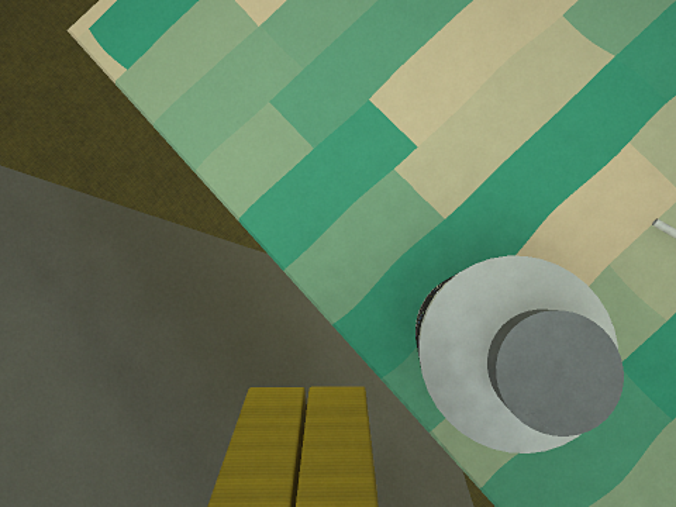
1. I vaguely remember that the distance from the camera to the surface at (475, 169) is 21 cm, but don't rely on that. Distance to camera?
approx. 26.4 cm
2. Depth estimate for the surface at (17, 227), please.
approx. 32.5 cm
